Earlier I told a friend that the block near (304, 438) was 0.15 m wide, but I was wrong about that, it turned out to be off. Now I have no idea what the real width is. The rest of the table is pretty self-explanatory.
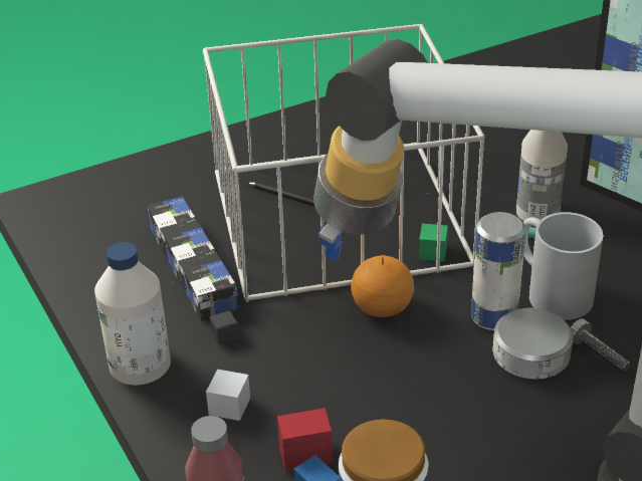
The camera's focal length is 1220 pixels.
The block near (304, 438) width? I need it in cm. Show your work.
Depth ≈ 118.6 cm
Opposite edges: (280, 444), (331, 435)
Apparent size = √((331 - 280)² + (444 - 435)²) = 52 px
Real size = depth · apparent size / focal length = 118.6 · 52 / 1220 = 5.1 cm
